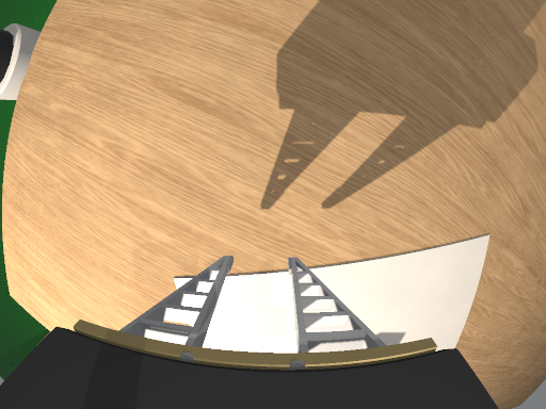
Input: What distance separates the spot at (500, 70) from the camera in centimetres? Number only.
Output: 15.2
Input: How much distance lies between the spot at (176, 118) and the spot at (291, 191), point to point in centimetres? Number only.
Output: 10.1
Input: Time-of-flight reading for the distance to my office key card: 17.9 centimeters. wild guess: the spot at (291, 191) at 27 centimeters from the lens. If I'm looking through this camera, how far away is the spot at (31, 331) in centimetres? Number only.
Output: 102.7
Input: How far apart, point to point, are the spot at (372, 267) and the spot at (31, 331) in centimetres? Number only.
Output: 219.7
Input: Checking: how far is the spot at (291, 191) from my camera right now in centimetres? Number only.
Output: 18.2
